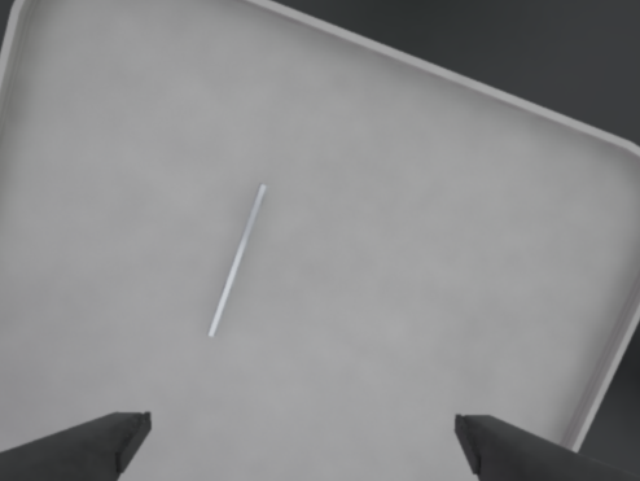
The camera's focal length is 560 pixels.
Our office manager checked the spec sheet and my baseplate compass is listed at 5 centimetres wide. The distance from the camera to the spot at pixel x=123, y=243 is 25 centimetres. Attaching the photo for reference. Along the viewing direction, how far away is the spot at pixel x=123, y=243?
25 centimetres
